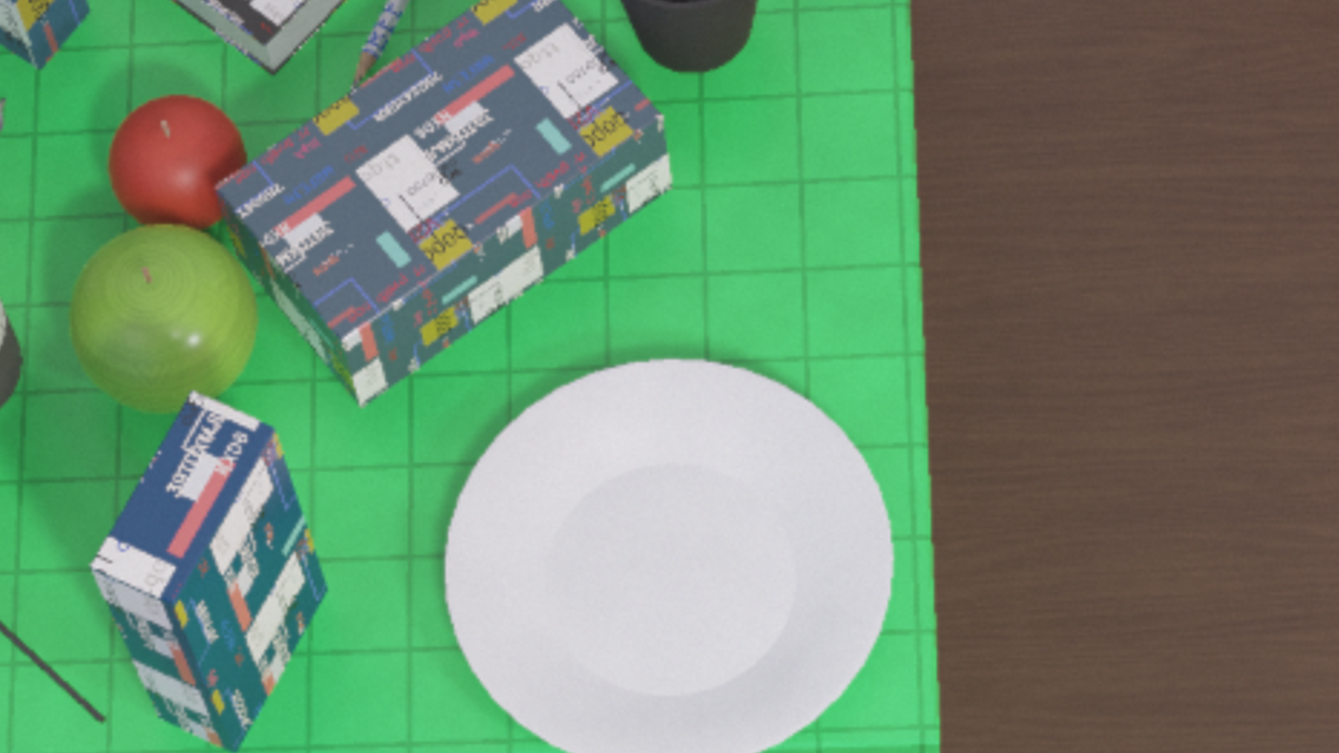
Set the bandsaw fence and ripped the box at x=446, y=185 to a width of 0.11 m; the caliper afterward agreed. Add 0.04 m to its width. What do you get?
0.15 m
